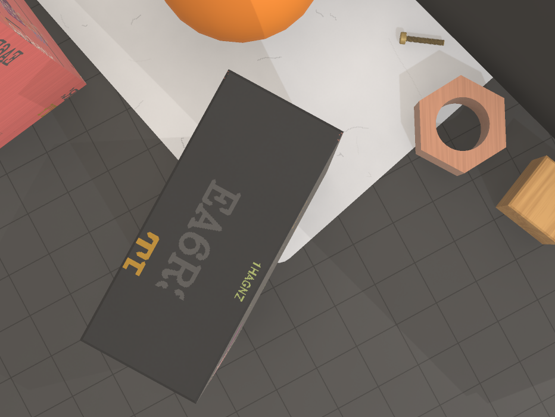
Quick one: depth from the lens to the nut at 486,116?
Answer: 426 millimetres
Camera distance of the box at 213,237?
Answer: 275 millimetres
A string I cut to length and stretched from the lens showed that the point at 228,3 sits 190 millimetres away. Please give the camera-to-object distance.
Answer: 190 millimetres
